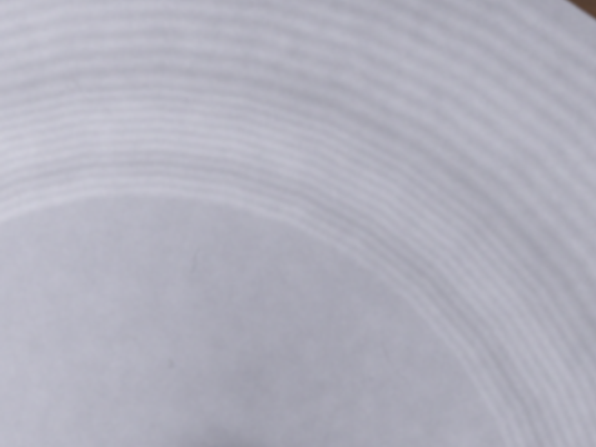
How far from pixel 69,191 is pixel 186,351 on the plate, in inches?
1.2 inches

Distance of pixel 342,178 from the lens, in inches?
6.1 inches

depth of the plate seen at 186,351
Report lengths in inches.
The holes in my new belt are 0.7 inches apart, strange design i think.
6.1 inches

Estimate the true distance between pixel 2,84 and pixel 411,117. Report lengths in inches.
2.3 inches

